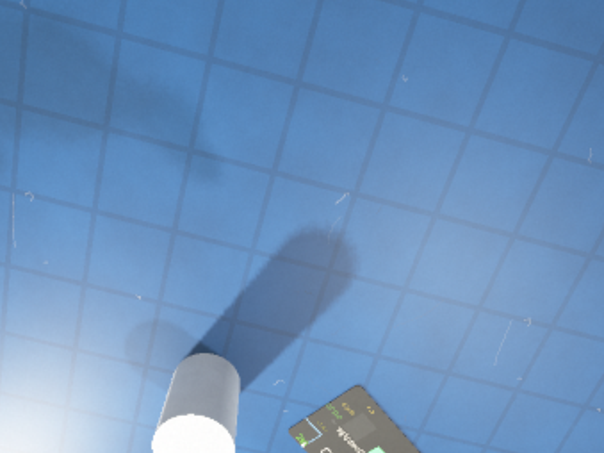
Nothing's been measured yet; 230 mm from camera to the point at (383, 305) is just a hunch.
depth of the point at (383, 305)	275 mm
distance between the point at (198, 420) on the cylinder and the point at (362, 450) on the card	126 mm
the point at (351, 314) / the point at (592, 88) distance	153 mm
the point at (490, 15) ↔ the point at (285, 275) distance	151 mm
